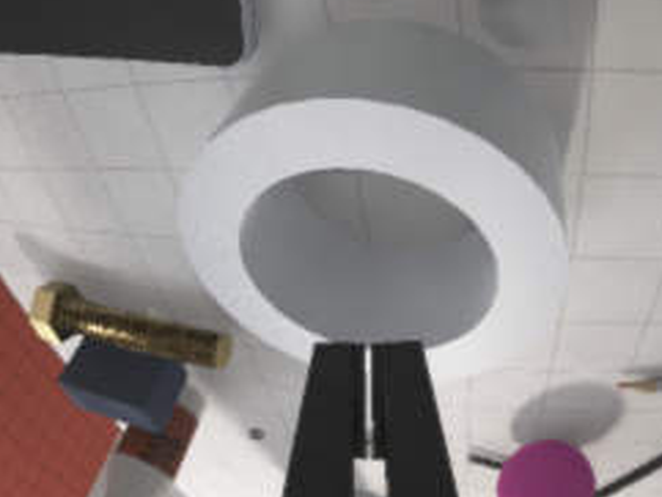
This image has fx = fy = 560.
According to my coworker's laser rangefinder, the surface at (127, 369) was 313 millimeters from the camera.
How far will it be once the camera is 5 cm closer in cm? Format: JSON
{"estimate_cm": 26.3}
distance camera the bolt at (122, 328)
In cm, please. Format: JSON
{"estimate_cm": 28.5}
